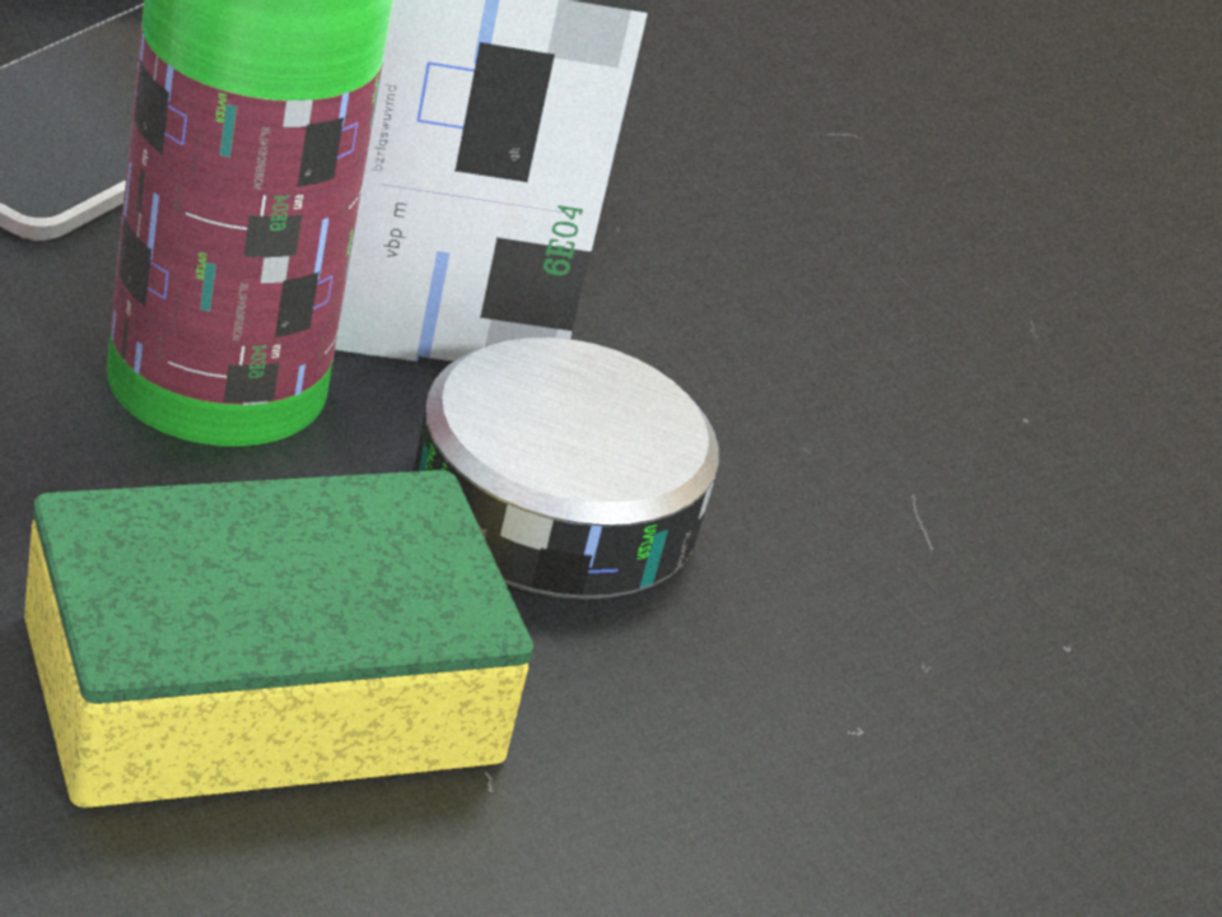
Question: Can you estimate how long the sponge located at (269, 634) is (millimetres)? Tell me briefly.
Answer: 120 millimetres, roughly.

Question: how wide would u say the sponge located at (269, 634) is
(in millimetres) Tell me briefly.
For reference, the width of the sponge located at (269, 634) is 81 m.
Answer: I think there's been a mix-up: it looks like 81 millimetres, not 81 m.

